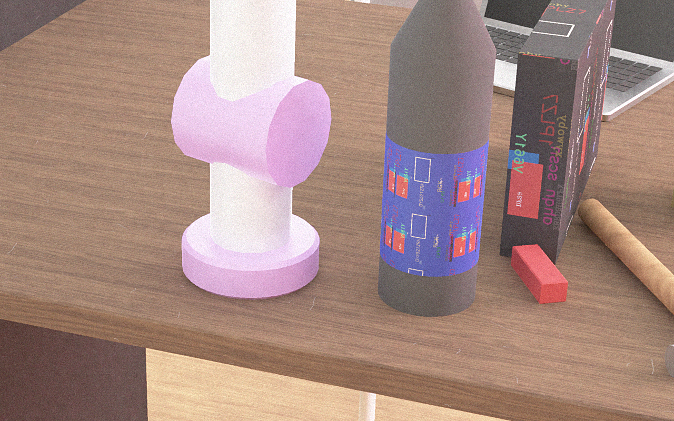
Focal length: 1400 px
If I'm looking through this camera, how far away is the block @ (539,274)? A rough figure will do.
1.26m.
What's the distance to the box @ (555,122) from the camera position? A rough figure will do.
1.27m.
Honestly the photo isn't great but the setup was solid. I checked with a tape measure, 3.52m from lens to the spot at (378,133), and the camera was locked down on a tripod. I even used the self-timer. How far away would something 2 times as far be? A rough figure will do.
7.04m.
